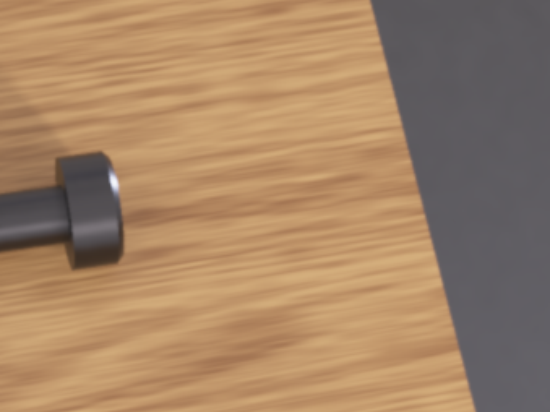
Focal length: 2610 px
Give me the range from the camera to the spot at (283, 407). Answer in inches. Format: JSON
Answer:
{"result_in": 34.1}
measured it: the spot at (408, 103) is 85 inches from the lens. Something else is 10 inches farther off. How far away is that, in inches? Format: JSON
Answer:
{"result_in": 95}
